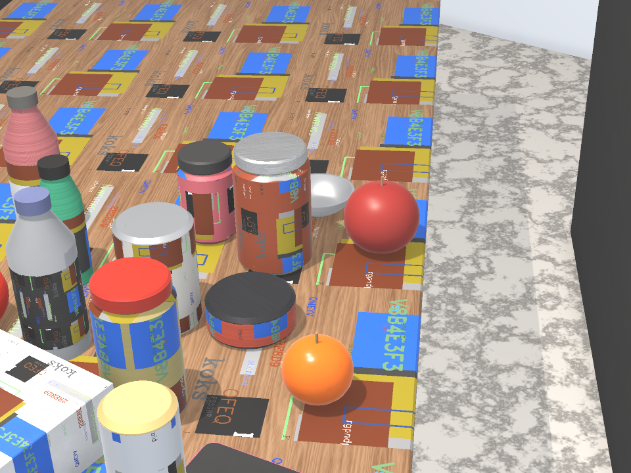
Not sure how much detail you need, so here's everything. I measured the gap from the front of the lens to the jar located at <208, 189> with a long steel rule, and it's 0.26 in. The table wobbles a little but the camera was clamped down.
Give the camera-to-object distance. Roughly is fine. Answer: 0.26 in can't be right. It looks like about 42 in.
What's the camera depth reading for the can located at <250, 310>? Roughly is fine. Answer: 37 in
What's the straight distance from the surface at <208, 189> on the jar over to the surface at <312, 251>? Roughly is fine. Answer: 5 in
